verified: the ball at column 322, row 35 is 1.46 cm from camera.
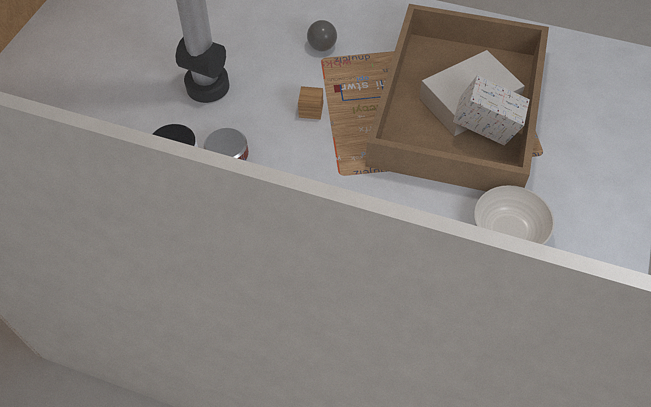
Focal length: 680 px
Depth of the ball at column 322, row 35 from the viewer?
Roughly 1.46 m. The 1.46 cm figure must have the wrong number or unit.
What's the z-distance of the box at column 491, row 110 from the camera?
1.25 m
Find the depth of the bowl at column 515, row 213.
1.26 m
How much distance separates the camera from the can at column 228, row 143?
1.32 m
